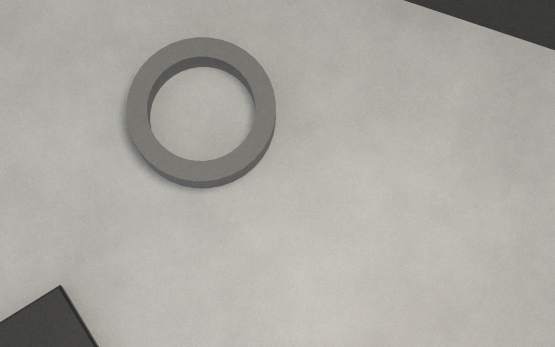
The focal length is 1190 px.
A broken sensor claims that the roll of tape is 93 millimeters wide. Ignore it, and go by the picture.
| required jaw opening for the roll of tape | 104 millimeters |
